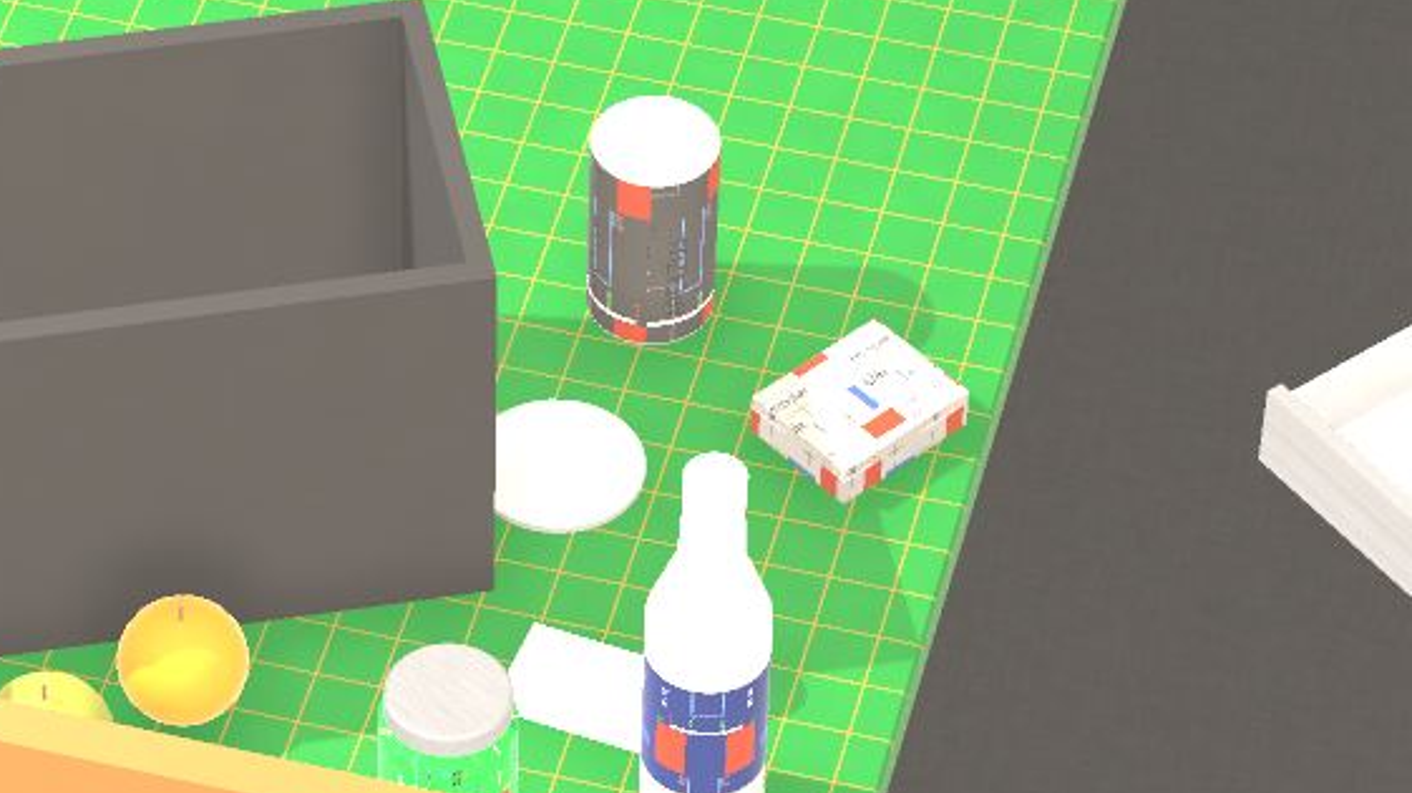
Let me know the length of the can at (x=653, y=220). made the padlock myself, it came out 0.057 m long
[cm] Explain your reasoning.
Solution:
Depth ≈ 335.9 cm
Edge pixels: (650, 343), (656, 97)
Size in the image = sqrt((656 - 650)^2 + (343 - 97)^2) = 246 px
Focal length ≈ 6570 px
Real size = depth * size in the image / focal length = 335.9 * 246 / 6570 = 12.6 cm
